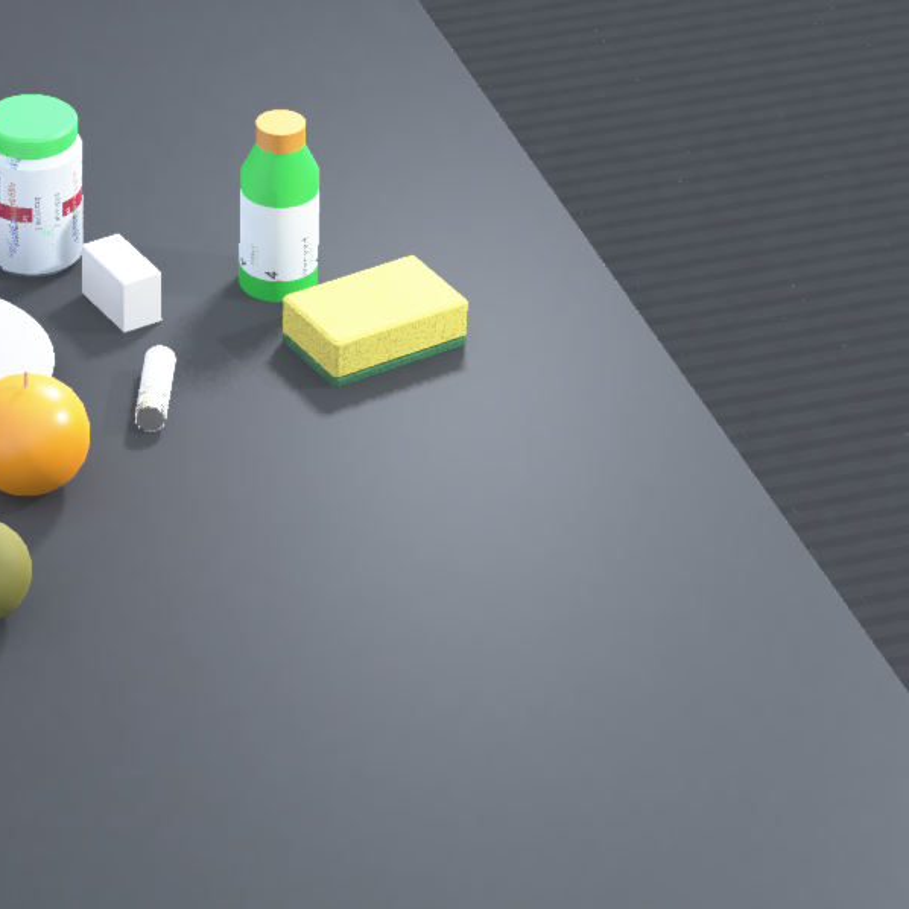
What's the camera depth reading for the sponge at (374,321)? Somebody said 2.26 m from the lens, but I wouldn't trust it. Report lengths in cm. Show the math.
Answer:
Physical span ≈ 10.5 cm
Endpoints: (291, 347), (458, 294)
Apparent span = √((458 − 291)² + (347 − 294)²) = 175 px
Focal length ≈ 4170 px
Distance from the camera = focal length × physical span / apparent span = 4170 × 10.5 / 175 = 250.2 cm
